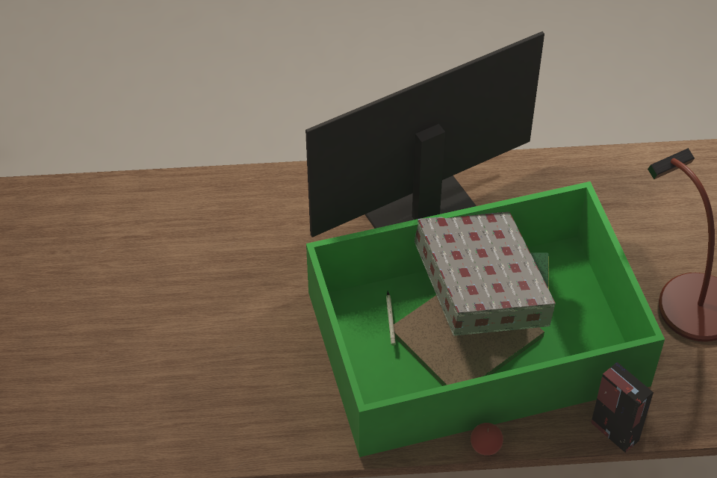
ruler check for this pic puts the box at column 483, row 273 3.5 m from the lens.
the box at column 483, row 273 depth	3.5 m.
